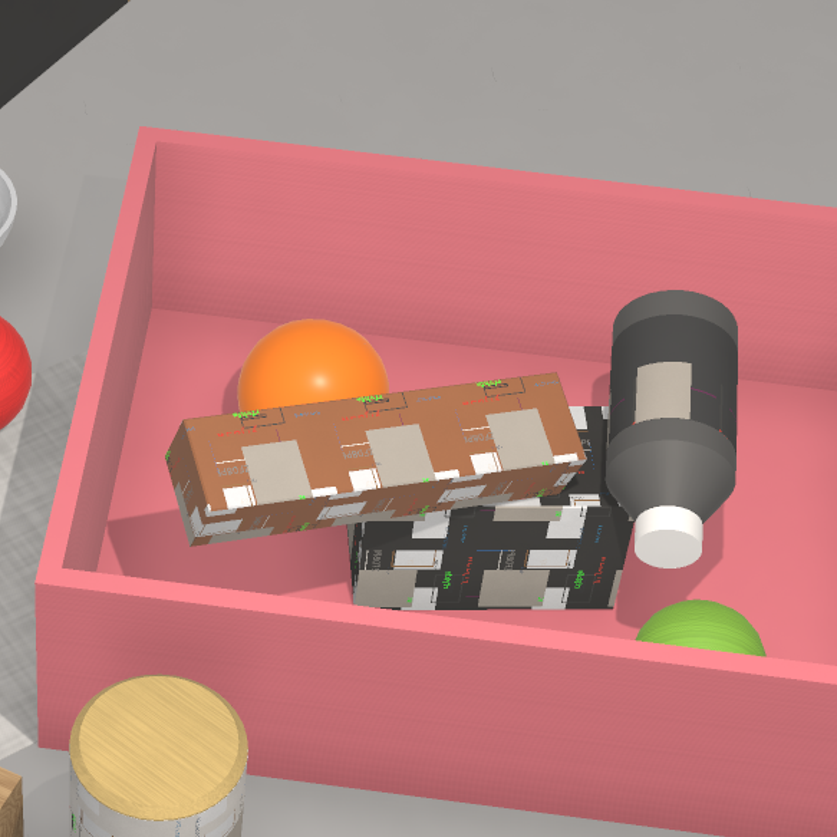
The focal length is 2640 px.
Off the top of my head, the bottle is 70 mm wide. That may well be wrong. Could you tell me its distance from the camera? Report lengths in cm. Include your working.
True size ≈ 5.7 cm
Edges: (608, 427), (736, 430)
Size in the image = √((736 - 608)² + (430 - 427)²) = 128 px
Depth = focal length · true size / size in the image = 2640 · 5.7 / 128 = 117.6 cm
